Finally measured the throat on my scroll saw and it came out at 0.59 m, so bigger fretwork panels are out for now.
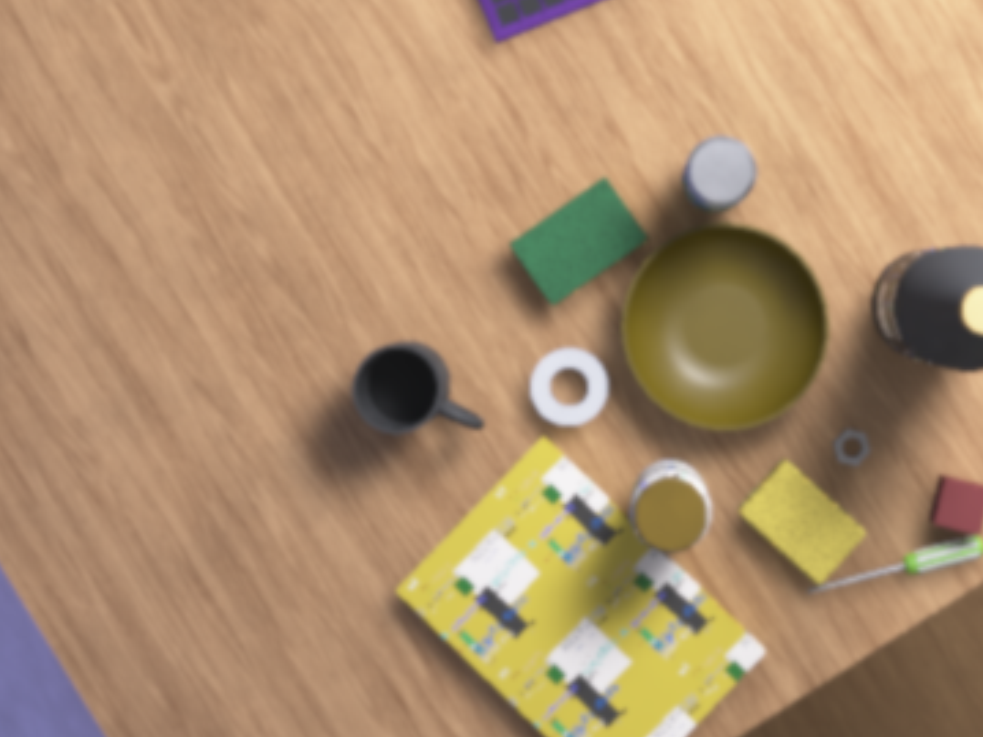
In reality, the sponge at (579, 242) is 0.06 m wide.
